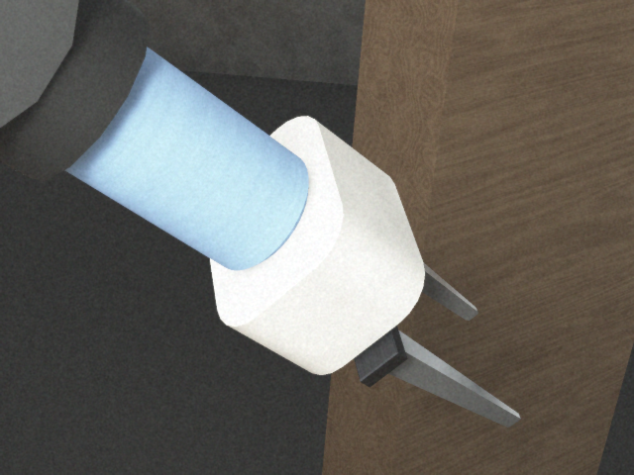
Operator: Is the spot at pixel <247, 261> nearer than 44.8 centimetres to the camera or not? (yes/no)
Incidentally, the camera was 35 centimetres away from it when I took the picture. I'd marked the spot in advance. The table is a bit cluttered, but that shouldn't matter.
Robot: yes
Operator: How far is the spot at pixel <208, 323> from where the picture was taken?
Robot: 212.1 centimetres
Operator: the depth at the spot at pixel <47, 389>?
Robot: 192.2 centimetres
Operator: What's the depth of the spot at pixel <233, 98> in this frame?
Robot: 302.8 centimetres
